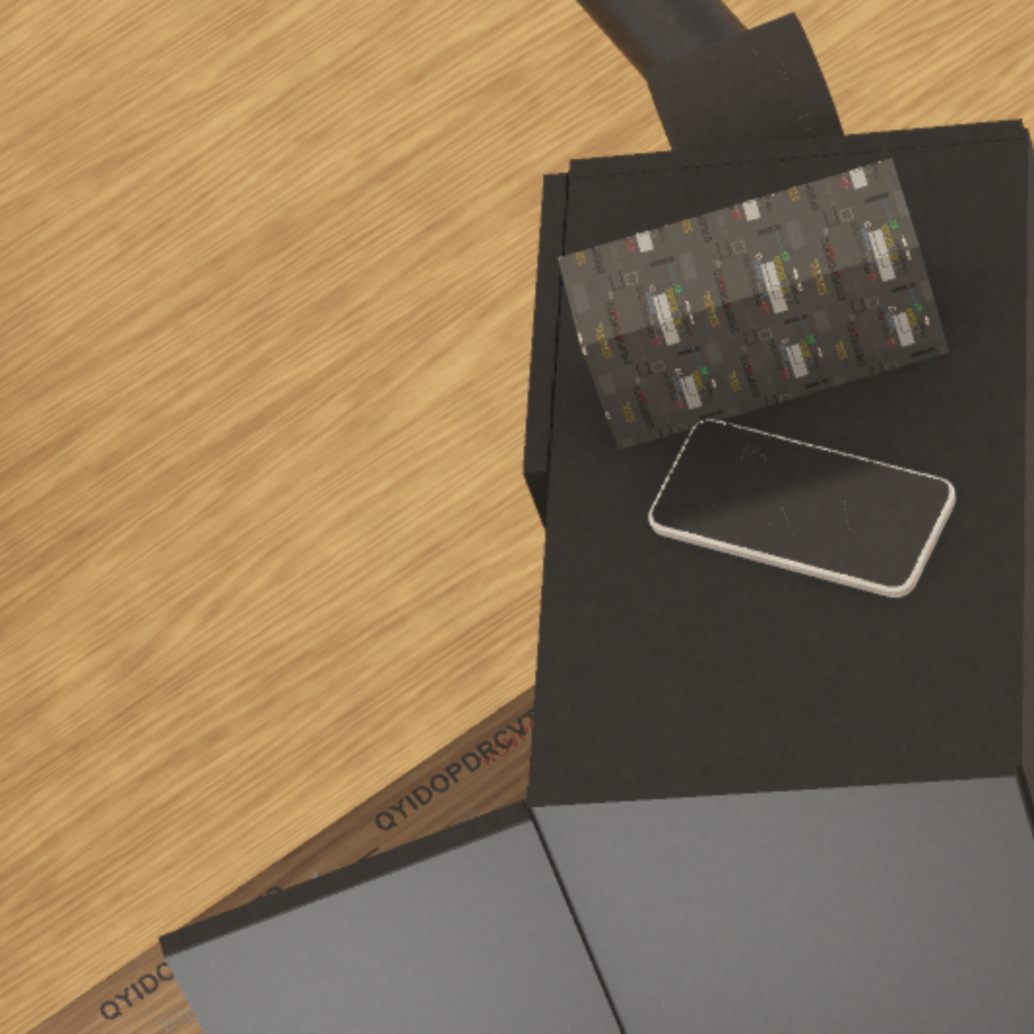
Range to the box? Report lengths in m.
3.06 m

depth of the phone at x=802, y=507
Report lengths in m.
3.08 m

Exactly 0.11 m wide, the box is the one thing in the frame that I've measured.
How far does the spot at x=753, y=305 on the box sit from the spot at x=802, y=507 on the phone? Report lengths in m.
0.11 m

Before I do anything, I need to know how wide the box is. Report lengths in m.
0.11 m

